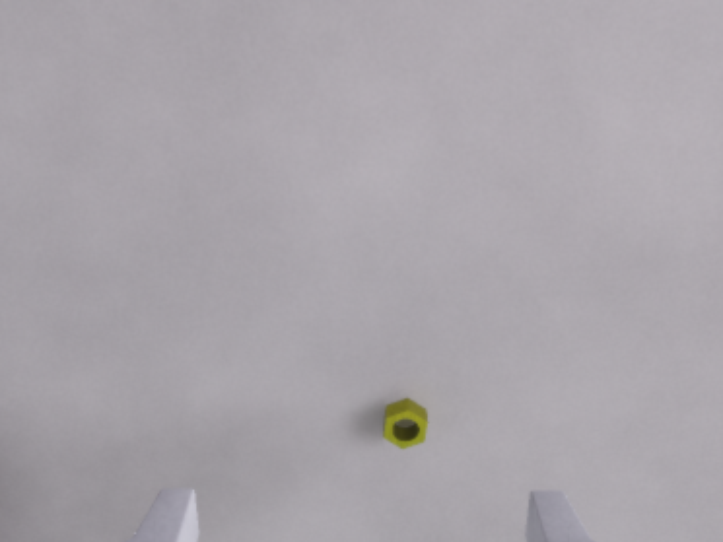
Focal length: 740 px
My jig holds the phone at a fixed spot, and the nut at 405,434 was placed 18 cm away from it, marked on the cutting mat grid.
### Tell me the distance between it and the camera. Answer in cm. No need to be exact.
18 cm

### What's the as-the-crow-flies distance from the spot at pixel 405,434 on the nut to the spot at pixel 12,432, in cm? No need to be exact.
10 cm

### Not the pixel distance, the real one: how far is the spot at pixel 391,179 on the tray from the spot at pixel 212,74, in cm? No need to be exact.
4 cm

